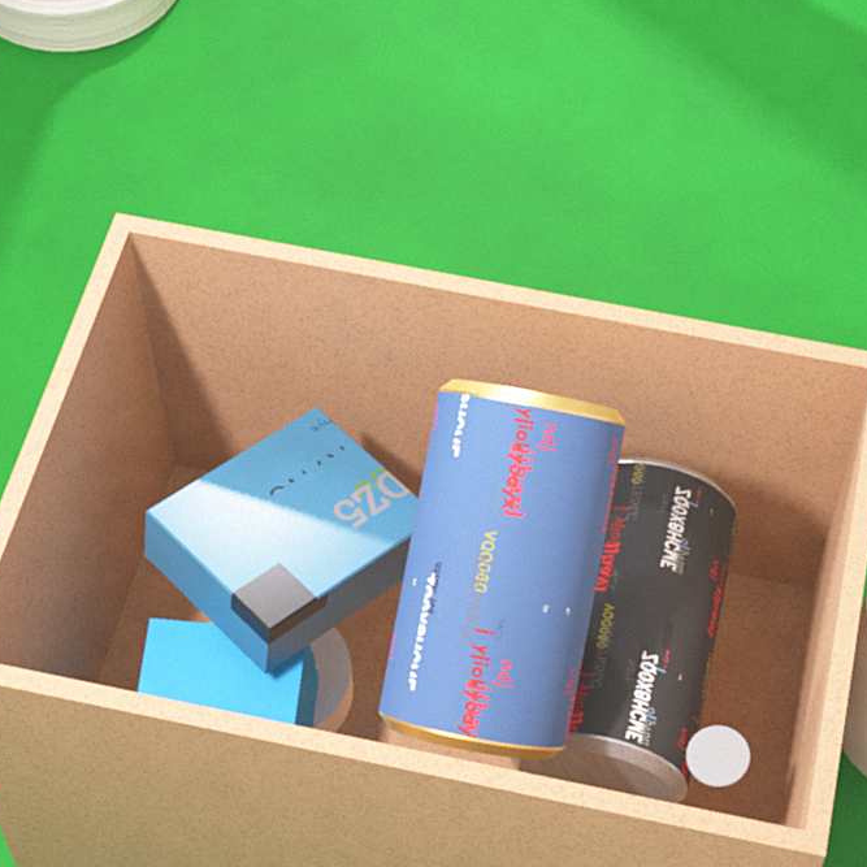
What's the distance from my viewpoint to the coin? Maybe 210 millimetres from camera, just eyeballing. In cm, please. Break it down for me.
Actual size ≈ 2.2 cm
Opposite edges: (686, 756), (749, 756)
Size in the image = 749 - 686 = 63 px
Focal length ≈ 2230 px
Distance from the camera = focal length × actual size / size in the image = 2230 × 2.2 / 63 = 77.9 cm
